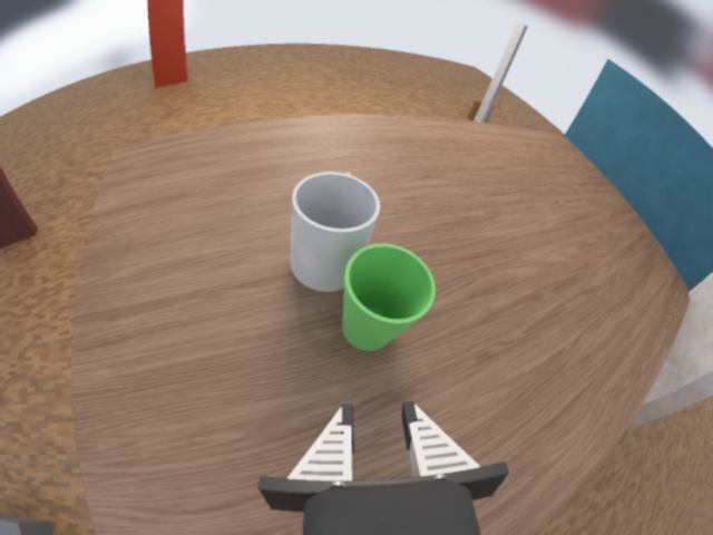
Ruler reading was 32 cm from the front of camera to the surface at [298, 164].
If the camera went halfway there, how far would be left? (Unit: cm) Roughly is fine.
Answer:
16 cm
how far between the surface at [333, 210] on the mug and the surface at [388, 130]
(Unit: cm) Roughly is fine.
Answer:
23 cm
